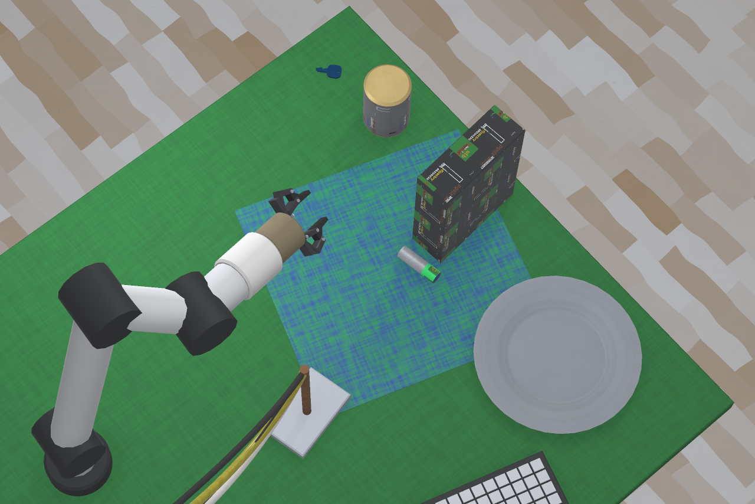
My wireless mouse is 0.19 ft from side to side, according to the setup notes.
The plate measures 0.8 ft across.
